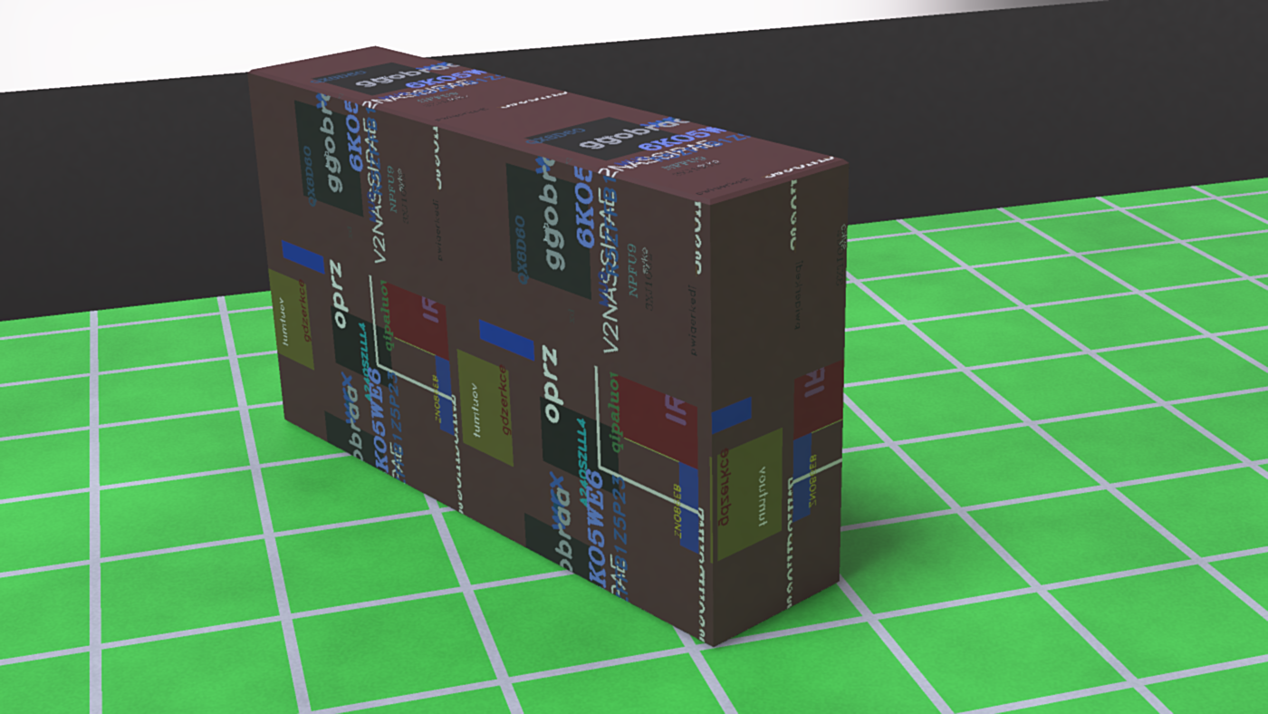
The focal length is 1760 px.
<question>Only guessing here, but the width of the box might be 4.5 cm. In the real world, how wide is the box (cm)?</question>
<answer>That'd be about 10.3 cm.</answer>
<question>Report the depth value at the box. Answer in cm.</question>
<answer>Depth: 37.3 cm.</answer>
